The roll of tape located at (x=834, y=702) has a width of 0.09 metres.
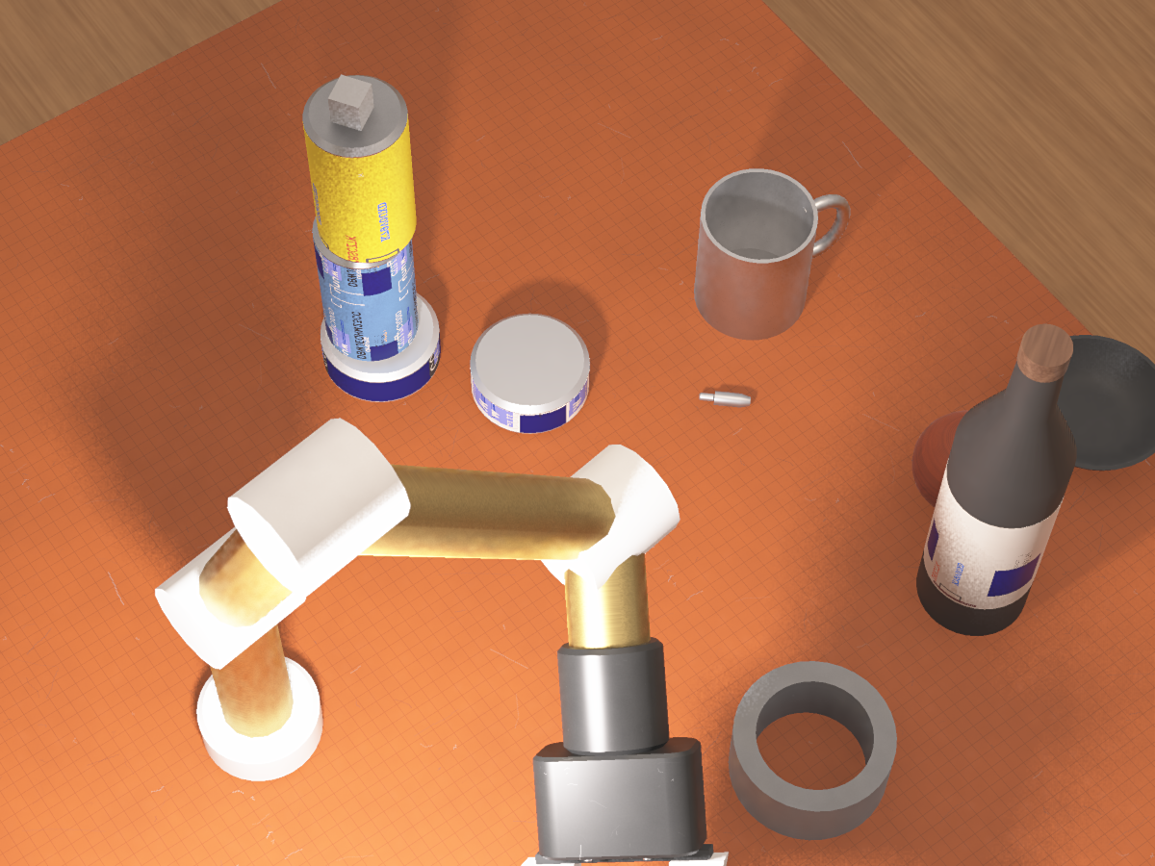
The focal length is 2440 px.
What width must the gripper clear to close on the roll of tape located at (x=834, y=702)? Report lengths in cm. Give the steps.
Real span = 9.0 cm (from the question)
So the width is 9.0 cm.
